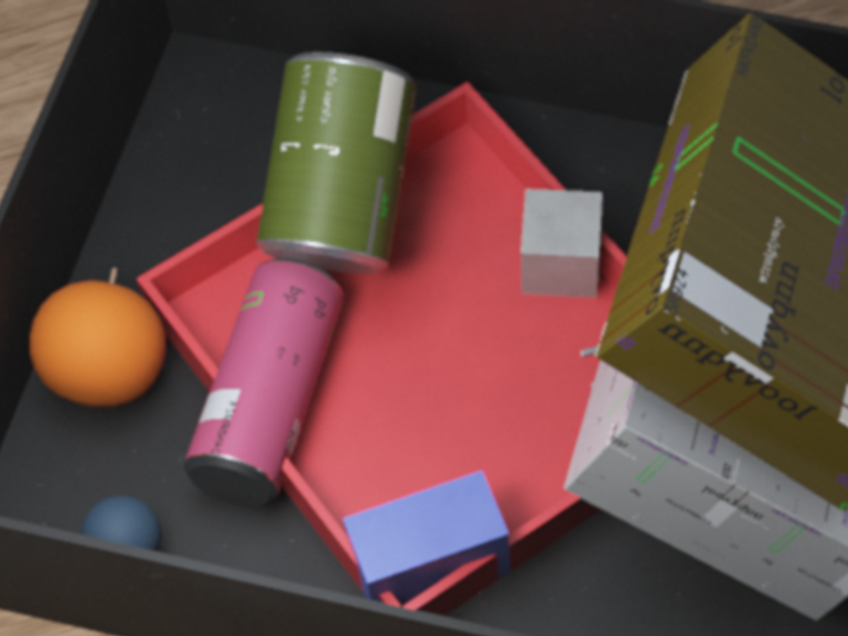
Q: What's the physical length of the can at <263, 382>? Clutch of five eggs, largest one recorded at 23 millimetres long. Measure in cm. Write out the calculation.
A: Depth ≈ 113.7 cm
Edge pixels: (223, 500), (304, 262)
Span in the image = √((304 − 223)² + (500 − 262)²) = 251 px
Focal length ≈ 2070 px
Actual span = depth × span in the image ÷ focal length = 113.7 × 251 ÷ 2070 = 13.8 cm
